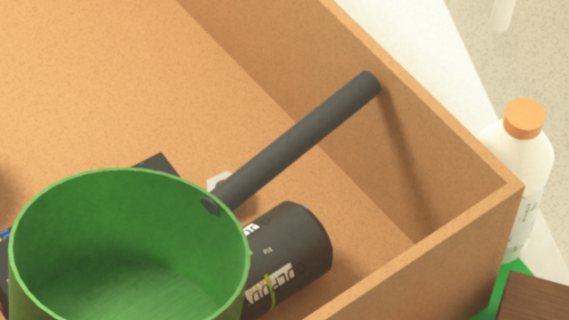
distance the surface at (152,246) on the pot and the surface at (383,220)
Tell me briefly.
Somewhere around 0.22 m.
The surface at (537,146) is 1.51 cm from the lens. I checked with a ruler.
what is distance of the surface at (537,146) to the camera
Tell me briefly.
About 1.51 m, going by the photo. Is 1.51 cm a typo?
